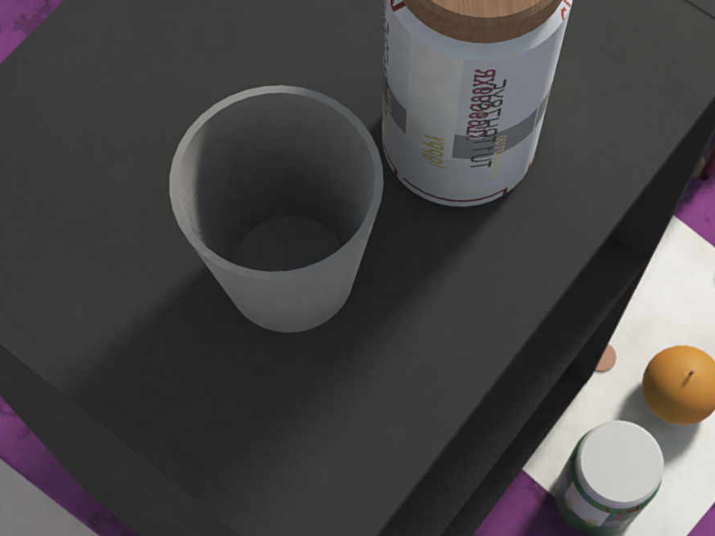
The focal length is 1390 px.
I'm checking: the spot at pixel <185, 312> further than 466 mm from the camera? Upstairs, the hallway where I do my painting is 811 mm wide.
Yes
